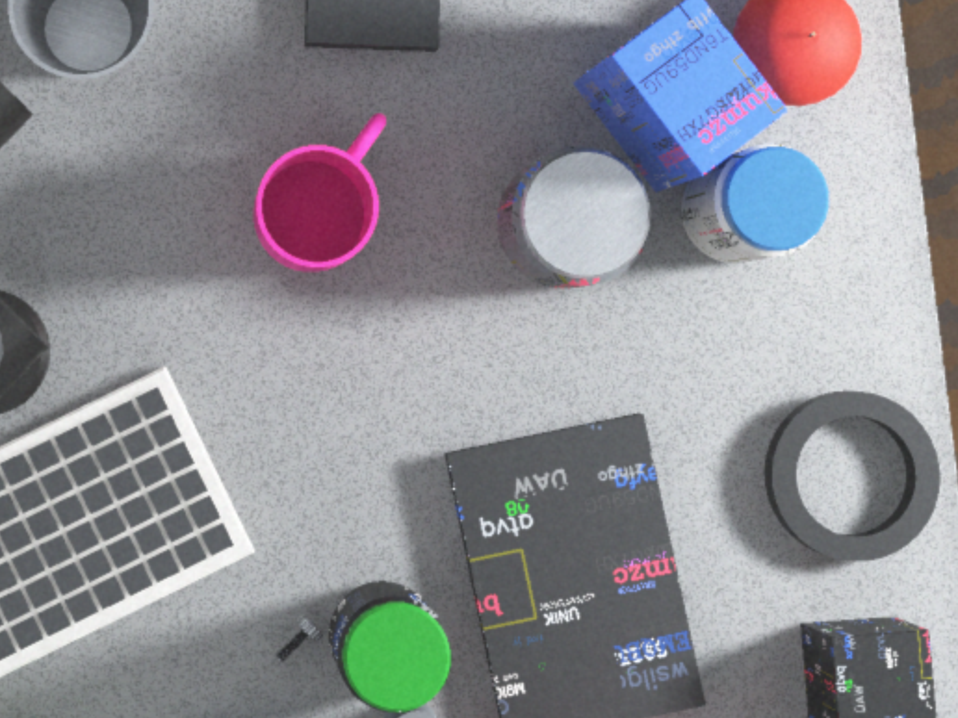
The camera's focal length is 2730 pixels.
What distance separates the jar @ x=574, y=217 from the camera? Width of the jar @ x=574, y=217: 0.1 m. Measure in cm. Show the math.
Physical span ≈ 10.0 cm (as stated)
Edges: (505, 253), (643, 184)
Apparent span = √((643 − 505)² + (253 − 184)²) = 154 px
Depth = focal length × physical span / apparent span = 2730 × 10.0 / 154 = 177.3 cm
